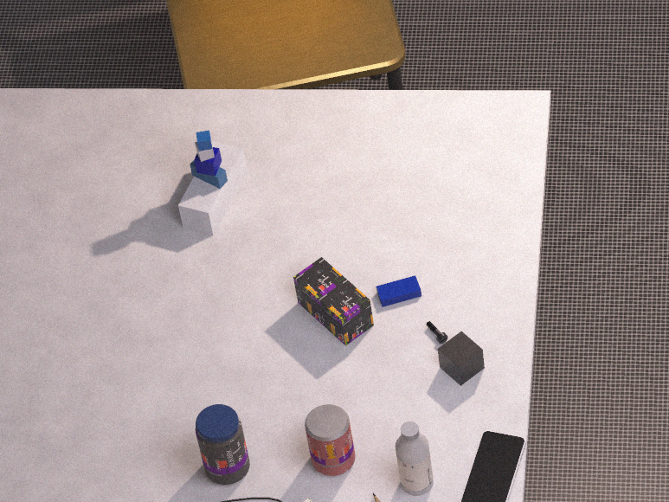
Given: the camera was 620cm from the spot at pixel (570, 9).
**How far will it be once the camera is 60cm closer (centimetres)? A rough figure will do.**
That comes to 560cm.

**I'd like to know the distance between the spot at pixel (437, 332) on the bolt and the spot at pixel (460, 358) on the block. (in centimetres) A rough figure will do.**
11cm

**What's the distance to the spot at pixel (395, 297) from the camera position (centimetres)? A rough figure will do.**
492cm.

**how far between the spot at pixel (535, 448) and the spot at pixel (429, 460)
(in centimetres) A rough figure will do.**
I get 88cm.

